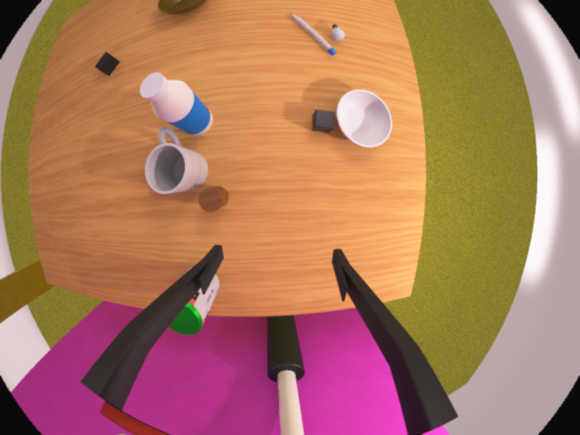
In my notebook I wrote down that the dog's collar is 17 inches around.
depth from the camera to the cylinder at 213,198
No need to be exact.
11 inches

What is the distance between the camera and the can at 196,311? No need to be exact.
9 inches

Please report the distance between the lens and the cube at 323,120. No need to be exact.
11 inches

